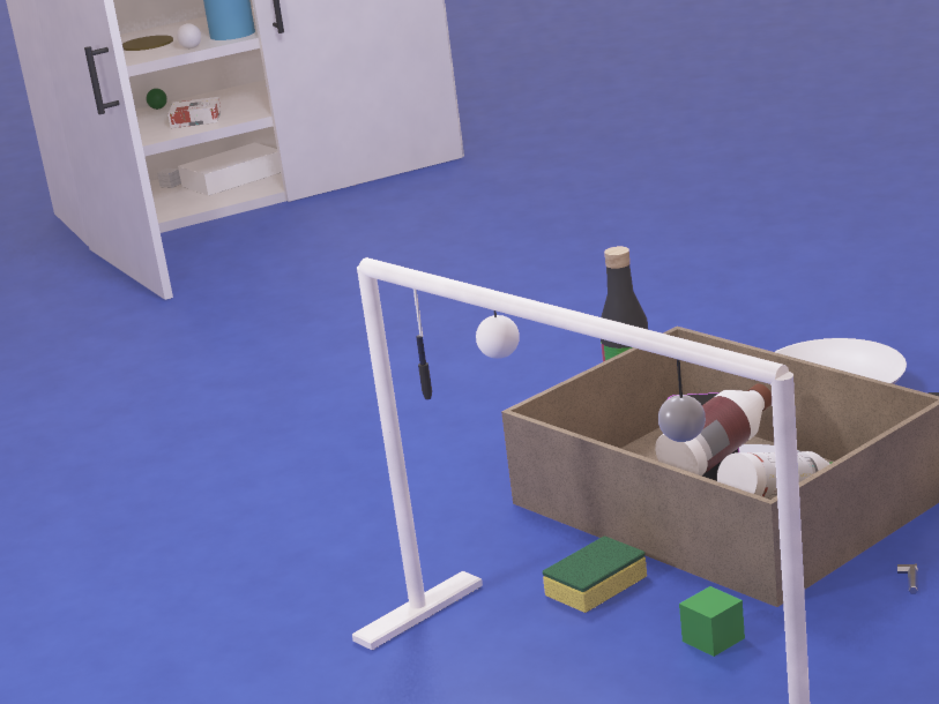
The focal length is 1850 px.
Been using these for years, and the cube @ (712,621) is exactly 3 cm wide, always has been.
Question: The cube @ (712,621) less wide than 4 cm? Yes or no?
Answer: Yes

